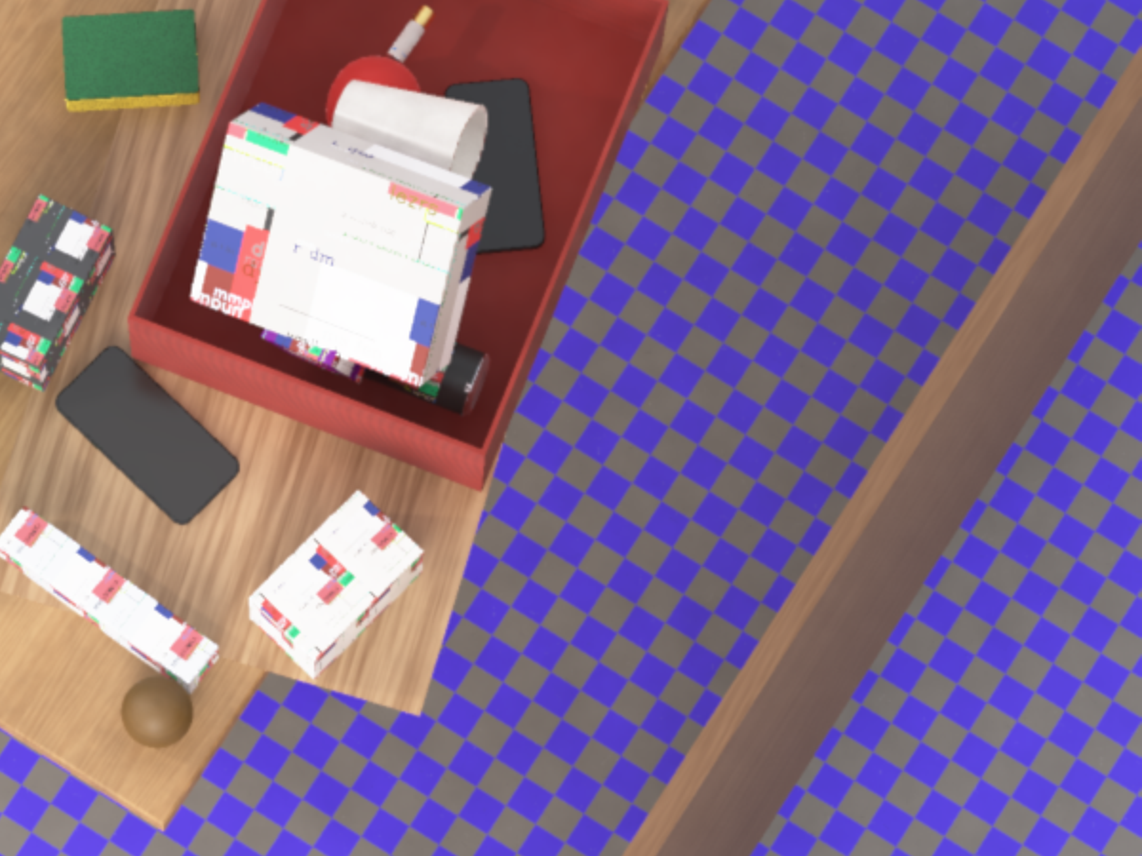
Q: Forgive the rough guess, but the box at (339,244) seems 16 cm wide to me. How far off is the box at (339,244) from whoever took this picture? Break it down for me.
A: Real span ~ 21.0 cm
Edges: (214, 197), (466, 290)
Apparent span = sqrt((466 - 214)**2 + (290 - 197)**2) = 269 px
Focal length ~ 6590 px
Depth = focal length * real span / apparent span = 6590 * 21.0 / 269 = 514.5 cm
